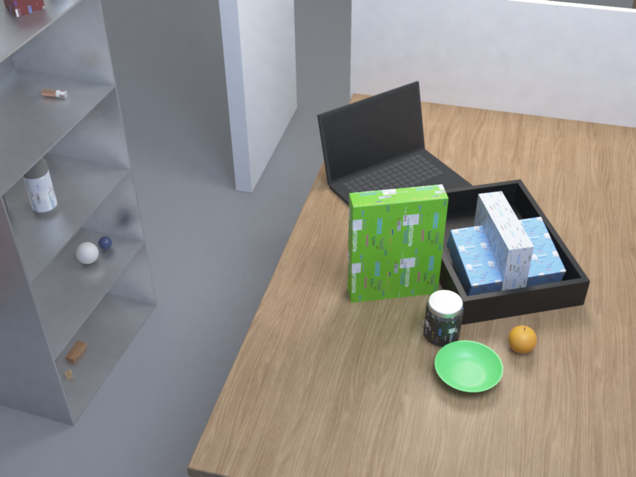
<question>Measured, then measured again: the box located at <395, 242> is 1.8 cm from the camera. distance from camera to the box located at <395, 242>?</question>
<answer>About 1.8 m, going by the photo. Is 1.8 cm a typo?</answer>
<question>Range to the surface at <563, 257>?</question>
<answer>I'd say 2 m.</answer>
